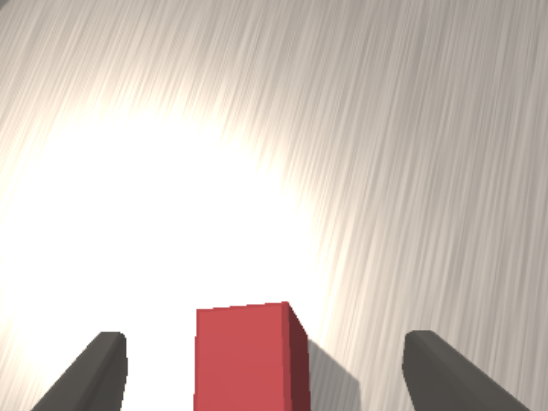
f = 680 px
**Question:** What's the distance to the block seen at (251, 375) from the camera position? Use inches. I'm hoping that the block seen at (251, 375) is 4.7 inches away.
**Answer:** Approximately 4.4 inches.

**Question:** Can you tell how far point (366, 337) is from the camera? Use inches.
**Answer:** Approximately 5.3 inches.

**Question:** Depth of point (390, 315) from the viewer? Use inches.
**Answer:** Approximately 5.4 inches.

